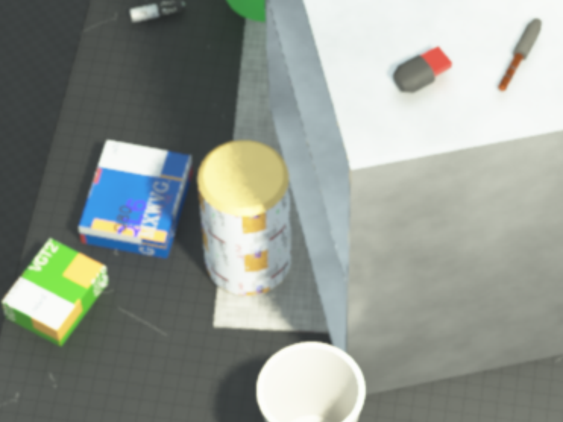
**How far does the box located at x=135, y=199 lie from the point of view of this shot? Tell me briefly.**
Looks like 160 centimetres.

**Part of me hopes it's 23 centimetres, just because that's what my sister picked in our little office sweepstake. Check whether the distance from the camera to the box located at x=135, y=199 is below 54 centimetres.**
No

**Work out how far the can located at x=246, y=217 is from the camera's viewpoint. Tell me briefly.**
About 148 centimetres from the camera.

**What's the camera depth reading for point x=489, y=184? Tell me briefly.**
About 132 centimetres from the camera.

